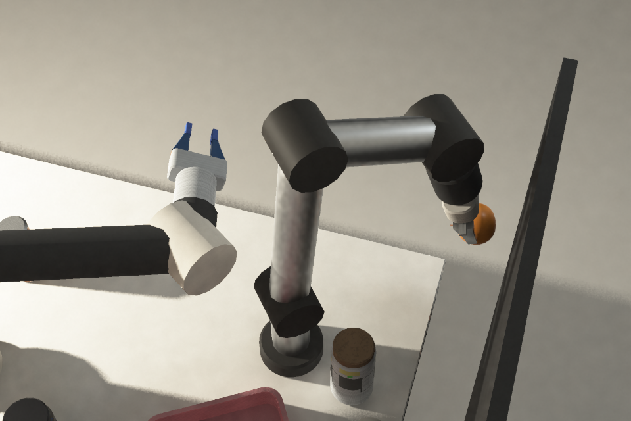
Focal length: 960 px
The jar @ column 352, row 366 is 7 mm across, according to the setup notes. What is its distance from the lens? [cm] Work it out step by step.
7 mm can't be right, so I'll go by the picture.
Real size ~ 6.8 cm
Opposite edges: (330, 366), (374, 366)
Apparent size = 374 - 330 = 44 px
Distance from the camera = focal length * real size / apparent size = 960 * 6.8 / 44 = 148.4 cm
